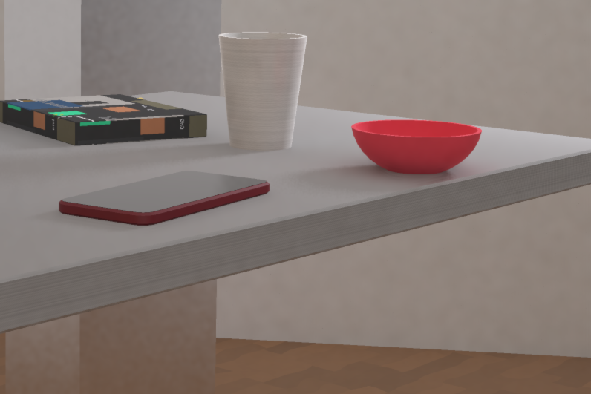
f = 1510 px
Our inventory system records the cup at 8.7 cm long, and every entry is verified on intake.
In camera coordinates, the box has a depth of 113.8 cm.
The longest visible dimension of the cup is 8.7 cm.
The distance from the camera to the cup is 110 cm.
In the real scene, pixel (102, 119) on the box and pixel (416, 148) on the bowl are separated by 25.5 cm, point to point.
